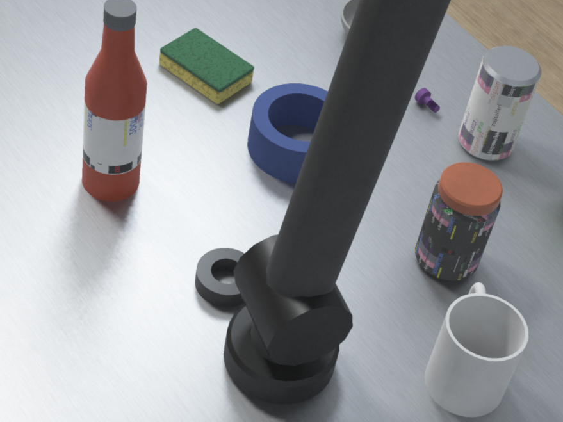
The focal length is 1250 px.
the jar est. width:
6.7 cm
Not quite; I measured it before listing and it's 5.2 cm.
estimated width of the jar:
5.2 cm
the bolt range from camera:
114.3 cm
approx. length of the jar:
9.8 cm
